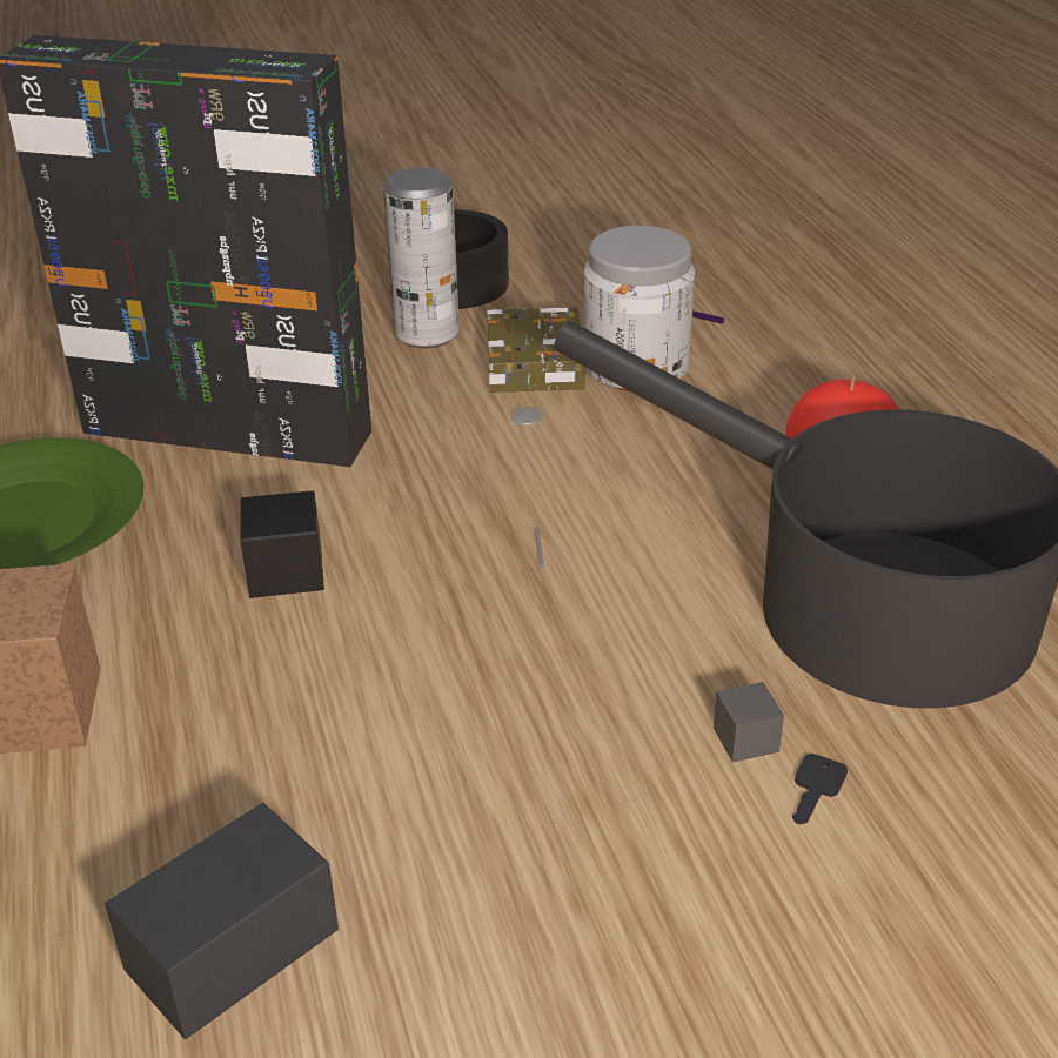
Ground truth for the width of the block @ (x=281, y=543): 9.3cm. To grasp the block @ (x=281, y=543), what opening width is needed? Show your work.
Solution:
Physical size ~ 9.3 cm (given)
So the width is 9.3 cm.
